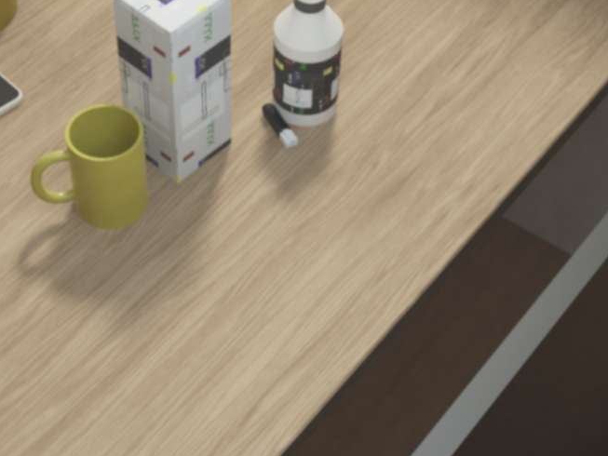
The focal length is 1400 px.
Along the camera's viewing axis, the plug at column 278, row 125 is 52 in out.
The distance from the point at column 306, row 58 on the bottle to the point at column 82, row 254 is 11 in.
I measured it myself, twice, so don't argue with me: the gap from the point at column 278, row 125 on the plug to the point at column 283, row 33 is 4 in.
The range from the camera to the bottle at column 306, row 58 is 54 in.
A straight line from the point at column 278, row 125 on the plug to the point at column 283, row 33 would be 4 in long.
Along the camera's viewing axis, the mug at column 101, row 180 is 51 in out.
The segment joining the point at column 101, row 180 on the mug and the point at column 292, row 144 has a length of 9 in.
